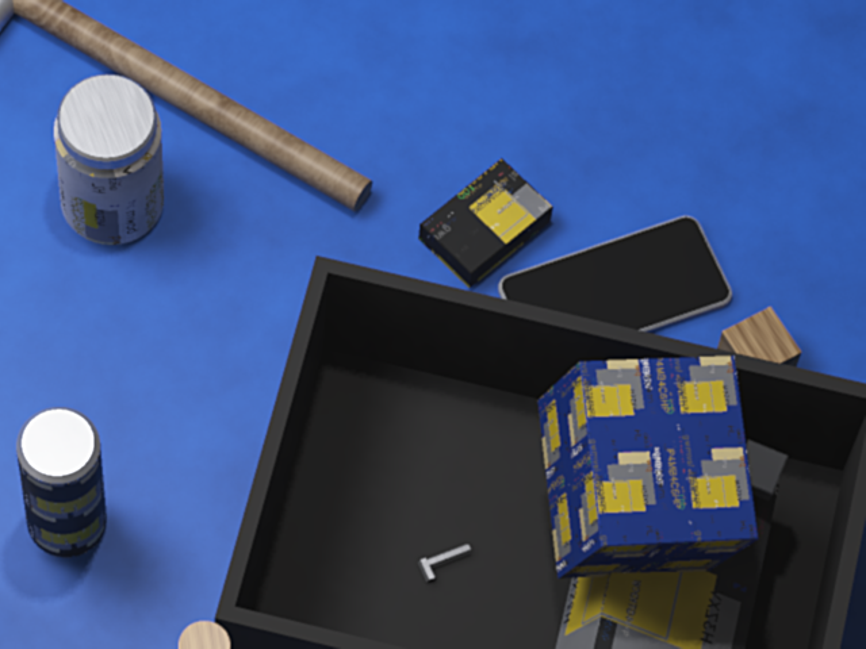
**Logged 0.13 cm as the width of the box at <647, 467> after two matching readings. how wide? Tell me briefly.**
0.13 cm can't be right. It looks like about 0.13 metres.

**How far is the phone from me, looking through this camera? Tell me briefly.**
Estimated at 2.38 metres.

